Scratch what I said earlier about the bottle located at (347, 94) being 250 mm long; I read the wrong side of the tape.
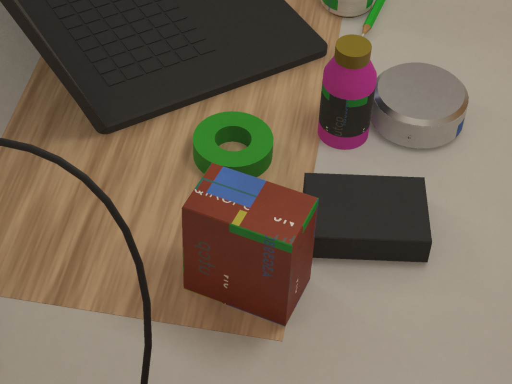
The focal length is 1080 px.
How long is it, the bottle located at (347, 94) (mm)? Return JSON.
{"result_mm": 105}
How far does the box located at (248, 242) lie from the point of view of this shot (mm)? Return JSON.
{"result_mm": 766}
